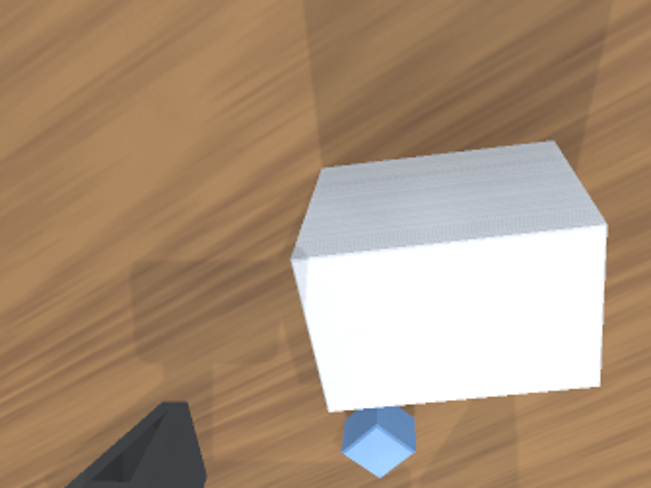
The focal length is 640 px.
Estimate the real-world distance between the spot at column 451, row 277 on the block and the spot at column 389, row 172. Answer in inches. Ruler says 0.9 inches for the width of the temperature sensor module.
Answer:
1.9 inches.
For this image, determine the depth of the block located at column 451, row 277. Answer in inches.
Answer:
5.2 inches.
